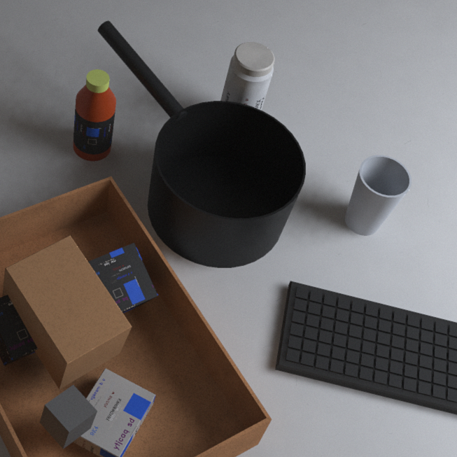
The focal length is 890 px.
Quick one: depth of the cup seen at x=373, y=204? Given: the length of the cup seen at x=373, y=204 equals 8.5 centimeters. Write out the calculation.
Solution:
Real size = 8.5 cm (from the question)
Endpoints: (347, 225), (398, 160)
Apparent size = sqrt((398 - 347)**2 + (225 - 160)**2) = 83 px
Distance from the camera = focal length * real size / apparent size = 890 * 8.5 / 83 = 91.1 cm
